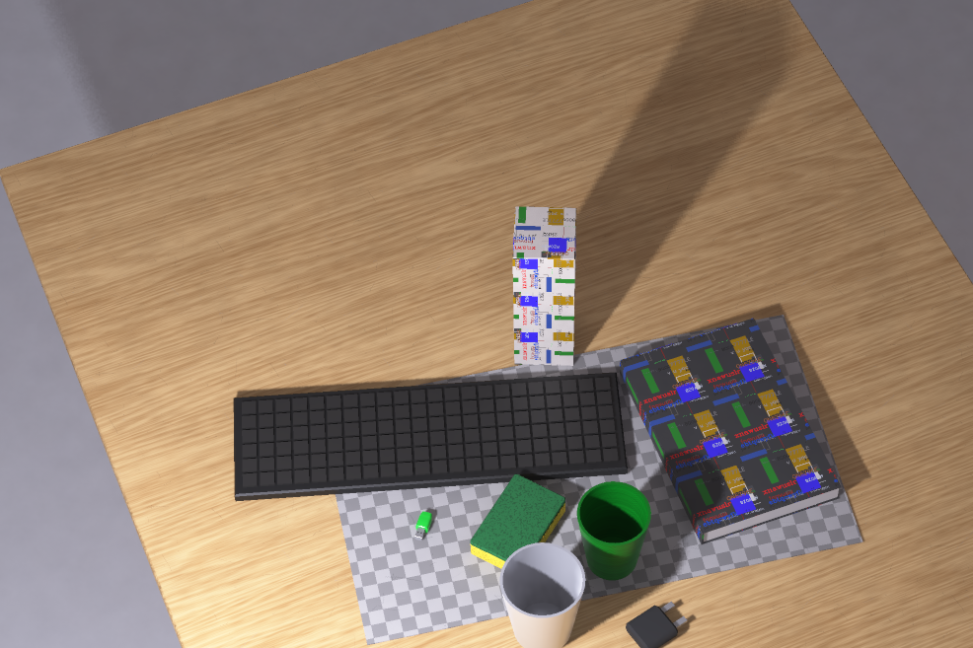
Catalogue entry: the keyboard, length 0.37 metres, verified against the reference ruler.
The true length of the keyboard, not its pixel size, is 0.37 metres.
